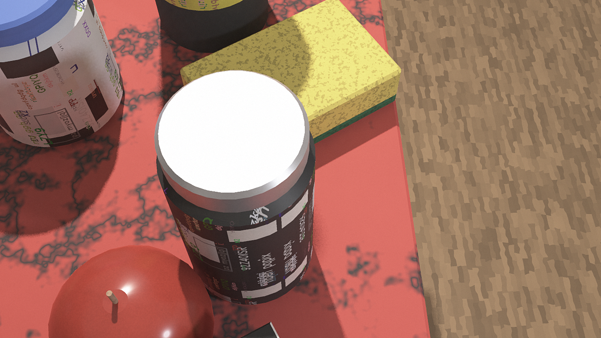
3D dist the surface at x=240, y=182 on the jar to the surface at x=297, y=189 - 2.9 centimeters
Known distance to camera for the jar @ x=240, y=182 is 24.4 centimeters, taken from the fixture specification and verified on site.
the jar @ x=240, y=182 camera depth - 24.4 centimeters
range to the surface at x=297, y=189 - 26.3 centimeters
